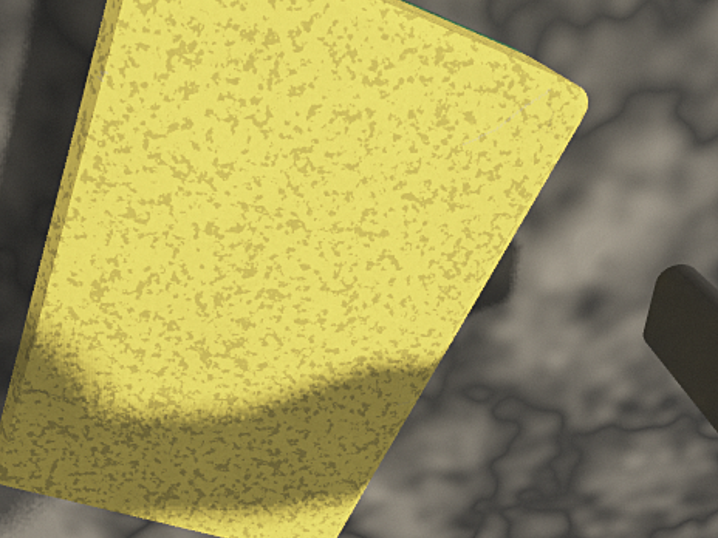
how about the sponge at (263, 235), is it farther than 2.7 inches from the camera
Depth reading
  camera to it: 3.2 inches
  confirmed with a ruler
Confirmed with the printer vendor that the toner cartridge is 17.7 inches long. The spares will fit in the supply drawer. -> yes
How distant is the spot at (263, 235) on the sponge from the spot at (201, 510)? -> It comes to 1.9 inches.
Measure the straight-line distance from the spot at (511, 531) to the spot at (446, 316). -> I get 3.4 inches.
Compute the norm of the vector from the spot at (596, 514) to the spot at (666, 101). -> Straight line: 3.7 inches.
